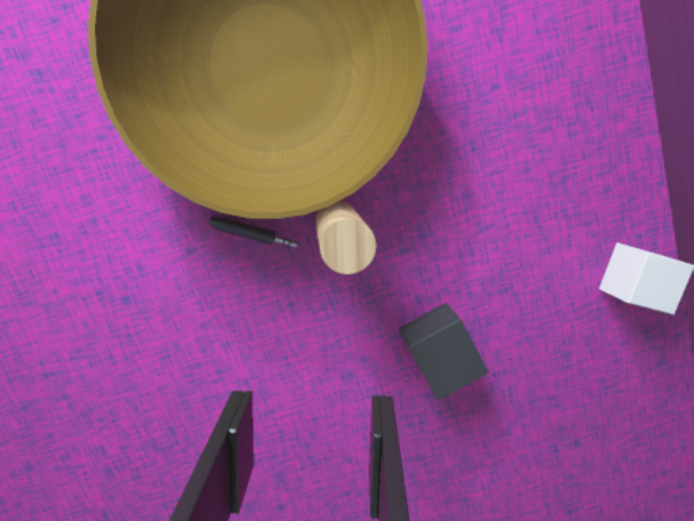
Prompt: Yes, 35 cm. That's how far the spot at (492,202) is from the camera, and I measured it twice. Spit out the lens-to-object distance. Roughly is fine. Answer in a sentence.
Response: The depth at the spot at (492,202) is 35 cm.

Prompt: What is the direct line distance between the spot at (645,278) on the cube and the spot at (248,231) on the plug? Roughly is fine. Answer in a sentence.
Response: Between the spot at (645,278) on the cube and the spot at (248,231) on the plug, the distance is 26 cm.

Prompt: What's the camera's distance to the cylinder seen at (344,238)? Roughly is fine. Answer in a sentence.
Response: The cylinder seen at (344,238) sits 26 cm from the camera.

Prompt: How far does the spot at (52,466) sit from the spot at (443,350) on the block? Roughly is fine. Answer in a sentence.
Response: In the real scene, the spot at (443,350) on the block and the spot at (52,466) are separated by 29 cm, point to point.

